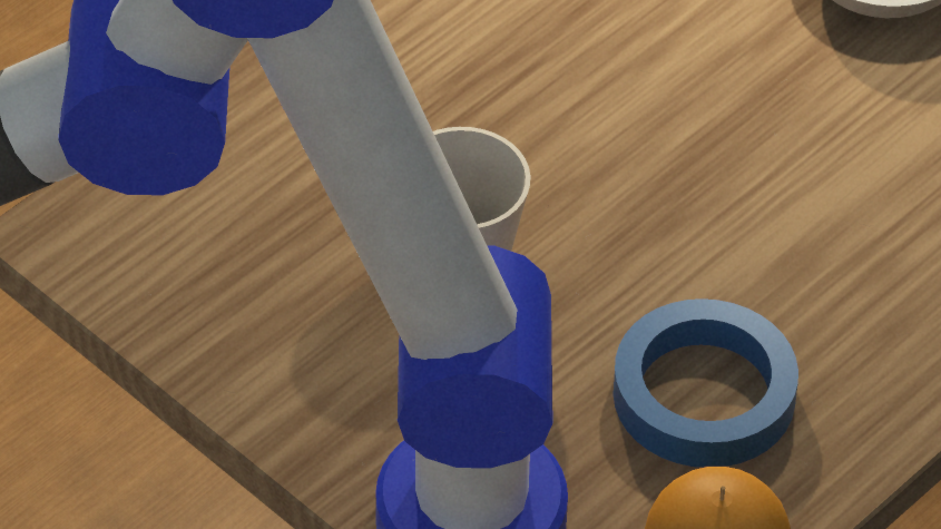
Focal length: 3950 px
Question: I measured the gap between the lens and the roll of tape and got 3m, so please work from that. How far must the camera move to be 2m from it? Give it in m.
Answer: 1m.

